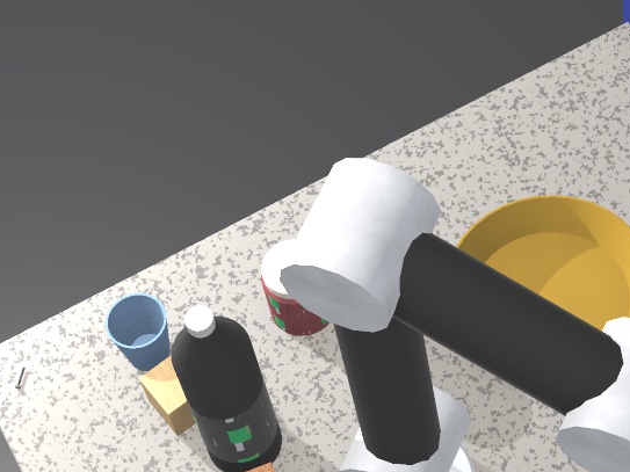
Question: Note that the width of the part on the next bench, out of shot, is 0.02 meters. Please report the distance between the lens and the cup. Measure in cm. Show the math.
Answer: True size ~ 7.5 cm
Opposite edges: (117, 347), (165, 311)
Size in pixels = sqrt((165 - 117)**2 + (347 - 311)**2) = 60 px
Focal length ~ 2180 px
Distance from the camera = focal length * true size / size in pixels = 2180 * 7.5 / 60 = 272.5 cm
